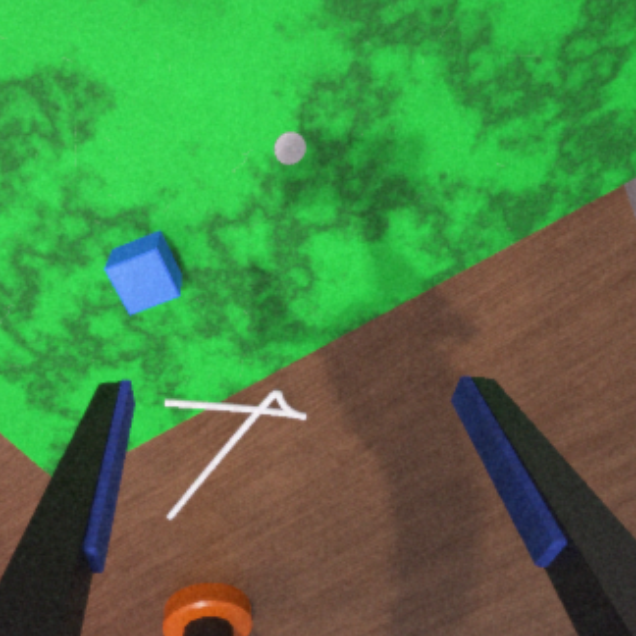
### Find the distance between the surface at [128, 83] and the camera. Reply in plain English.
The camera is separated from the surface at [128, 83] by 23.4cm.

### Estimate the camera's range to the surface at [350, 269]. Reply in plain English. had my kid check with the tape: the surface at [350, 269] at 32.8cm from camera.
The depth of the surface at [350, 269] is 32.8cm.

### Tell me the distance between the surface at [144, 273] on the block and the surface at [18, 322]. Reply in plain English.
The direct distance between the surface at [144, 273] on the block and the surface at [18, 322] works out to 11.1cm.

